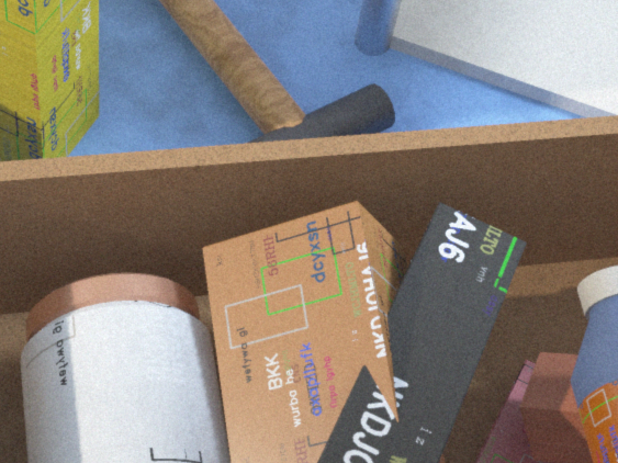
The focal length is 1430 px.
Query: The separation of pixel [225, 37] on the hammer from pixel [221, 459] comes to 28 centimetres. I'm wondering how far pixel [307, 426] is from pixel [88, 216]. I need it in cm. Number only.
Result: 14.5
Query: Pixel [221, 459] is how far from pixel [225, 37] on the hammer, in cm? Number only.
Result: 28
